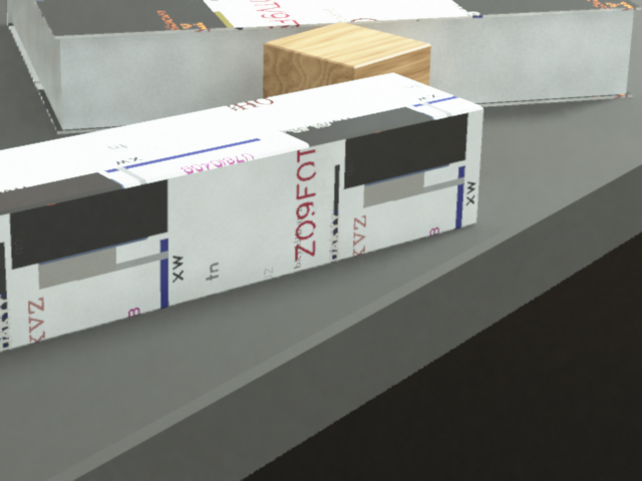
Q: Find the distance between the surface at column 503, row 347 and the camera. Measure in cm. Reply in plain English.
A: Maybe 138.1 centimetres.
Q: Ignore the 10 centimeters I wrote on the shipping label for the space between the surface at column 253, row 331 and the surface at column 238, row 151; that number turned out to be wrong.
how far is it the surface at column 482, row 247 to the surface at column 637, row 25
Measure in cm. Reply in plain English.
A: The distance is about 27.2 centimetres.
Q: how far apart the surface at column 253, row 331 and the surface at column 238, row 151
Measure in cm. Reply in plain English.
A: Roughly 5.1 centimetres.
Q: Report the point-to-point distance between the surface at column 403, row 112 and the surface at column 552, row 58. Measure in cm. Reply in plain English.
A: Roughly 15.1 centimetres.
